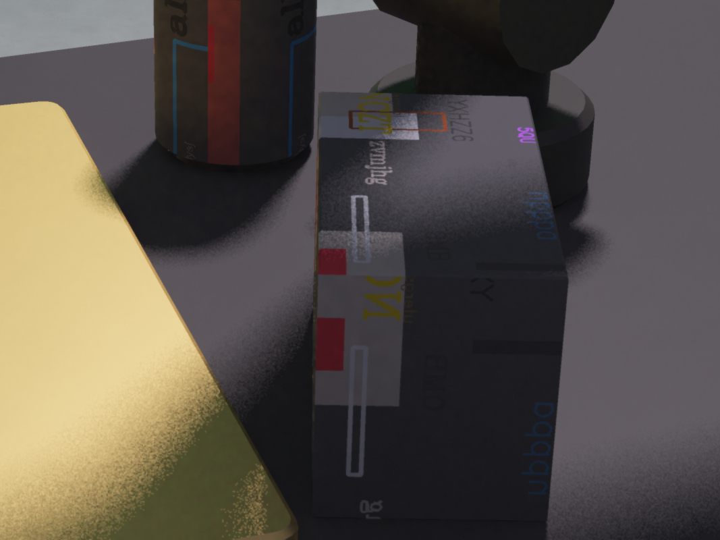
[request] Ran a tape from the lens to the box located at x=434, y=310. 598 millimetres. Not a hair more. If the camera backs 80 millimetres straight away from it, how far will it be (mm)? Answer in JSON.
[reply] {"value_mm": 678}
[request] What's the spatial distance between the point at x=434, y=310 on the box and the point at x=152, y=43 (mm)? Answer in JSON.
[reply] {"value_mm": 401}
